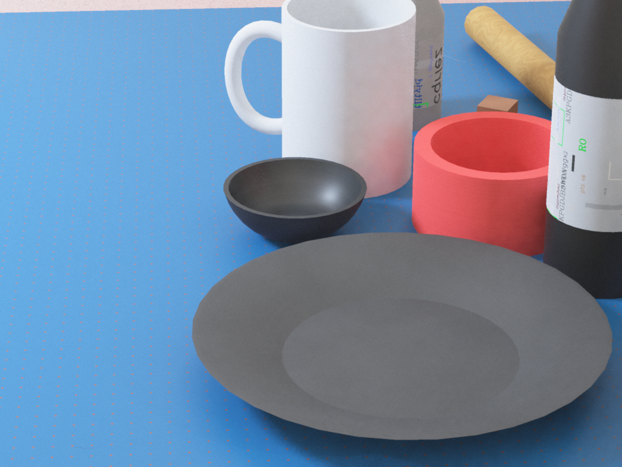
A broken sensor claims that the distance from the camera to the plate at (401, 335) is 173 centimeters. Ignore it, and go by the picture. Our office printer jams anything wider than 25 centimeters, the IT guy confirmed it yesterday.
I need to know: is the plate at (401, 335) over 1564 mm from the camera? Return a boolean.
false
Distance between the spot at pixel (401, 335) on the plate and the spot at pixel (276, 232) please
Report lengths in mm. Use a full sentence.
In the real scene, the spot at pixel (401, 335) on the plate and the spot at pixel (276, 232) are separated by 117 mm, point to point.
